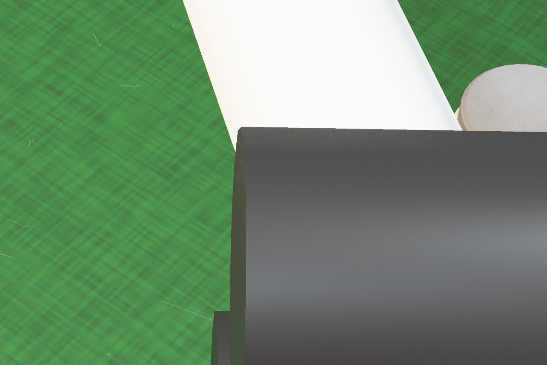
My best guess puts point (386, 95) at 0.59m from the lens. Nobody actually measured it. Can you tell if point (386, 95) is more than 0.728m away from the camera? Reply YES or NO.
NO
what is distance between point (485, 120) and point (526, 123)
0.018m
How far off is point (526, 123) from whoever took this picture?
0.731m
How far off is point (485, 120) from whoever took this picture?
0.731m
